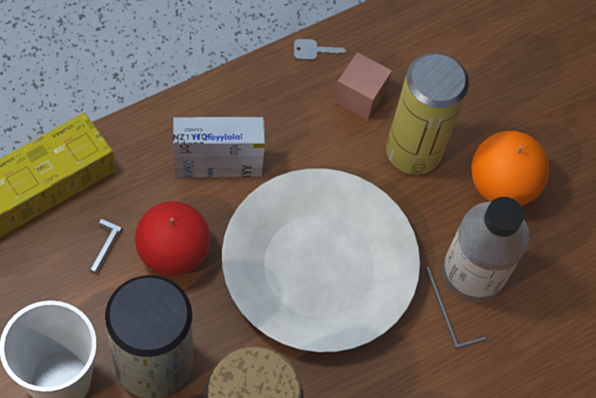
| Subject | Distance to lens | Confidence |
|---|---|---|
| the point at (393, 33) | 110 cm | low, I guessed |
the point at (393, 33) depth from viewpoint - 120.5 cm
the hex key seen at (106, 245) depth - 108.1 cm
